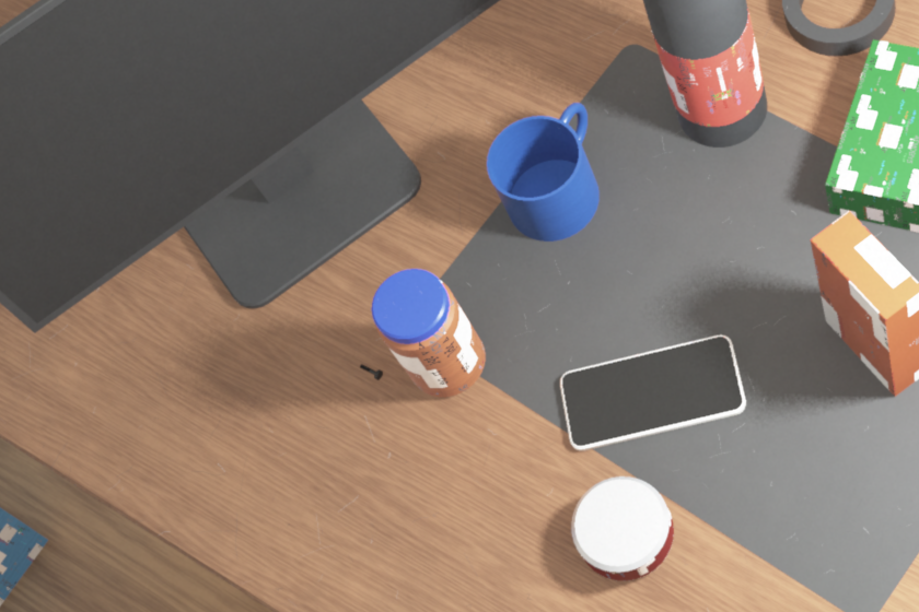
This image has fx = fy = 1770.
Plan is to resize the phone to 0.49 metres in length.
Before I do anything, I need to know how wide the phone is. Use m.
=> 0.08
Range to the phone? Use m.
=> 1.59
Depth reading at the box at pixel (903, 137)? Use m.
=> 1.6
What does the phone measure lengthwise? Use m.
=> 0.16
